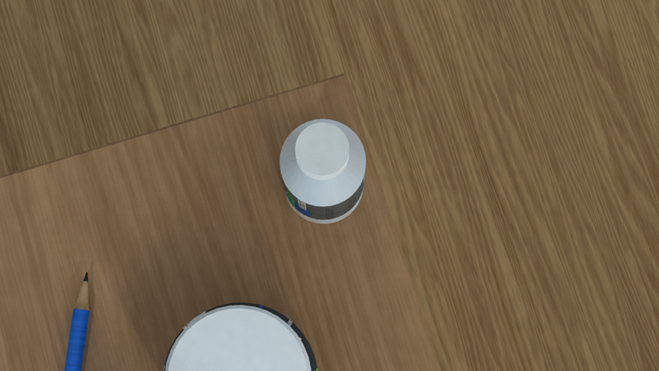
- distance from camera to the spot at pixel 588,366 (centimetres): 161.2
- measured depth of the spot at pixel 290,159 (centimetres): 73.9
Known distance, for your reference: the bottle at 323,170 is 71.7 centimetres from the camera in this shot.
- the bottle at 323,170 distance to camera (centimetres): 71.7
